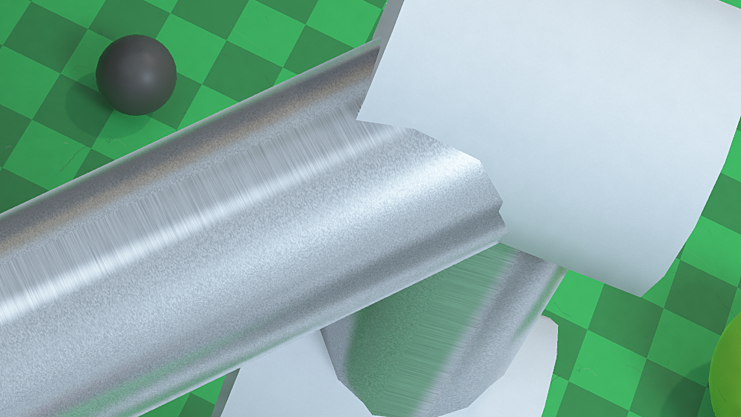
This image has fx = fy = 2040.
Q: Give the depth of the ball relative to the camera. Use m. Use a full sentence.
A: Relative to the camera, the ball sits at a depth of 0.853 m.
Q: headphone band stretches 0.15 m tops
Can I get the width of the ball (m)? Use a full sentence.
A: The ball has a width of 0.034 m.
